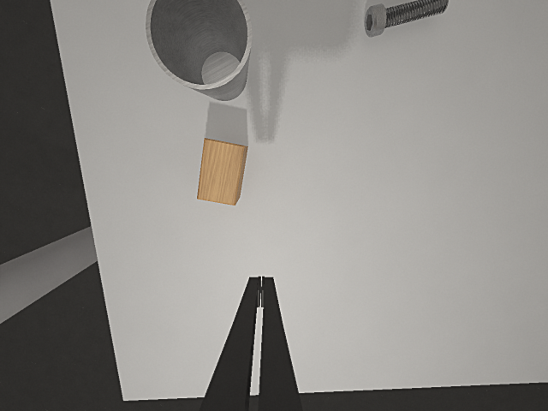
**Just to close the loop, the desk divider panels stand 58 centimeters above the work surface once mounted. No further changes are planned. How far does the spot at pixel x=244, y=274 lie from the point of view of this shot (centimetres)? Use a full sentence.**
The distance between the lens and the spot at pixel x=244, y=274 is 30 centimeters.

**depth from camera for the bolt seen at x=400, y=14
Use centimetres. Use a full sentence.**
The scene depth at the bolt seen at x=400, y=14 is 22.7 centimeters.

